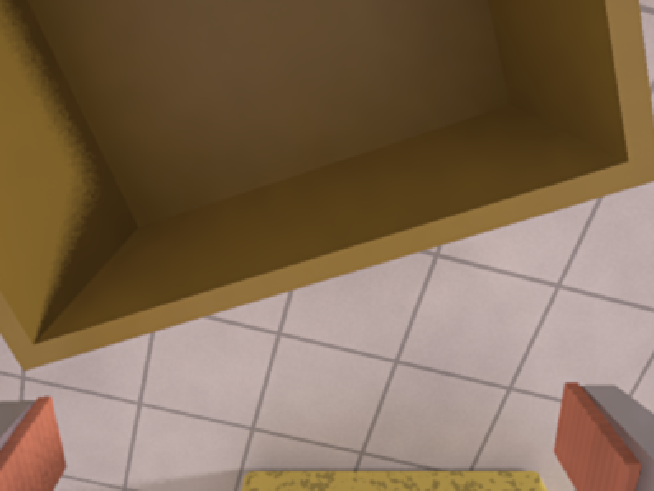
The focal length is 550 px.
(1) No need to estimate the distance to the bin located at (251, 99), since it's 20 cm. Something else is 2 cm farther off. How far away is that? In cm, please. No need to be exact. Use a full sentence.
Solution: Going by the figure you gave, it's 22 cm.
